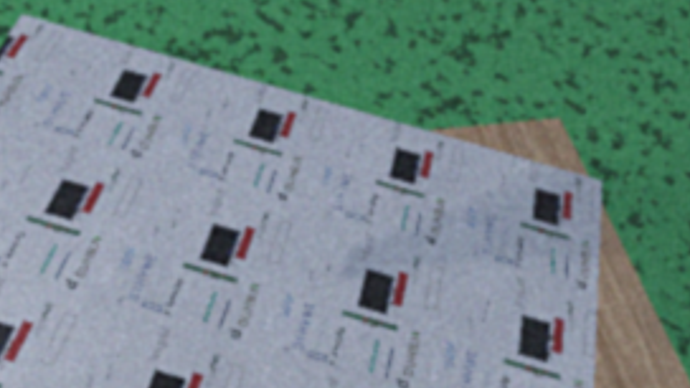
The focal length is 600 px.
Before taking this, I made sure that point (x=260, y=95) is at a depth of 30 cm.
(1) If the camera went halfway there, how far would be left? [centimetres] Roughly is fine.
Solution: 15
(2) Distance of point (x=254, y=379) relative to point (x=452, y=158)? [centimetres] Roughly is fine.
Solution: 14
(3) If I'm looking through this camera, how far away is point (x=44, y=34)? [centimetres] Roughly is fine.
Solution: 30
